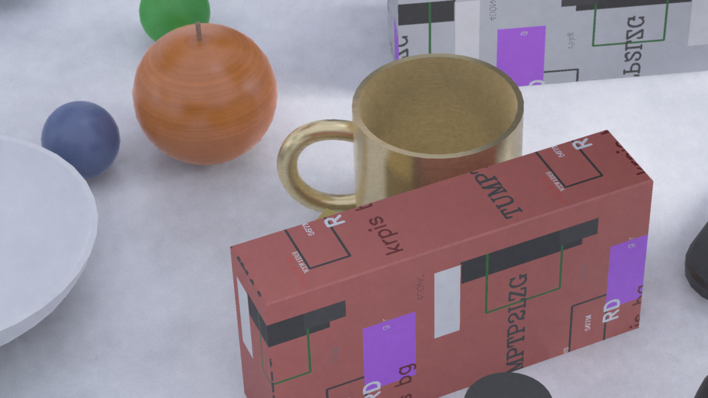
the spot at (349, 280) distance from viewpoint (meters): 0.749
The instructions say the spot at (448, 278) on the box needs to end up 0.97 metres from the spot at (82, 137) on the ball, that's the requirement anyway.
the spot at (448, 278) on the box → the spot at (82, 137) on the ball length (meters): 0.233
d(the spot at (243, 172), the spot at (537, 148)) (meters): 0.152
